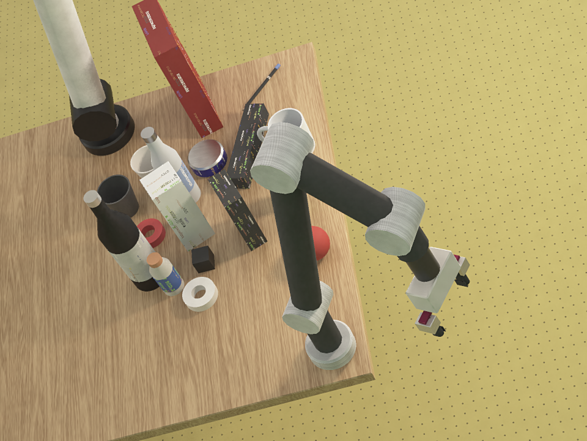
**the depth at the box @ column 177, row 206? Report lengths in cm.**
approx. 249 centimeters

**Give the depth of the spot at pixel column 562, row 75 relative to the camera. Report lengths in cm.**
approx. 341 centimeters

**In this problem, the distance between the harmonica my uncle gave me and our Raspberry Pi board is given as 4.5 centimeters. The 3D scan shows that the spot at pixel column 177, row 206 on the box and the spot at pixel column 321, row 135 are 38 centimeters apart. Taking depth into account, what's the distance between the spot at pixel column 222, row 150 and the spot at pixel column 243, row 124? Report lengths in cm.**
approx. 8 centimeters

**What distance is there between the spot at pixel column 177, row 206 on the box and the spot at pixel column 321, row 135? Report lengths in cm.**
38 centimeters

